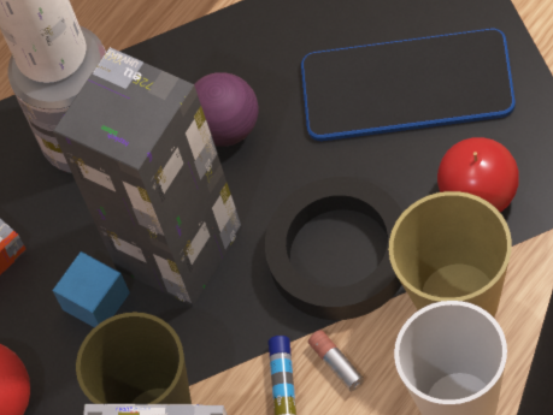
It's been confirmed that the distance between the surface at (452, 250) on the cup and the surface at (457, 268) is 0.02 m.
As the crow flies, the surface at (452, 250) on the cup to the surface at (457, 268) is 0.02 m.
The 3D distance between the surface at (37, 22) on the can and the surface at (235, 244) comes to 0.25 m.
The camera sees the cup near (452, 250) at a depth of 1.75 m.
